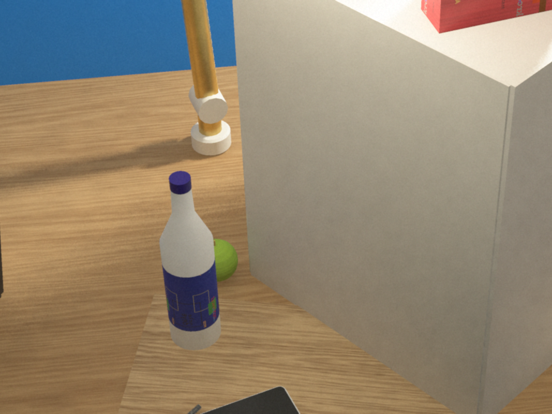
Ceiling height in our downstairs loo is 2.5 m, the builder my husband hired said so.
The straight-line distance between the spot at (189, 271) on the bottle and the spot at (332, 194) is 0.2 m.
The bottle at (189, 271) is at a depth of 1.9 m.
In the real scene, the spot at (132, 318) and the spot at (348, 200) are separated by 0.4 m, point to point.
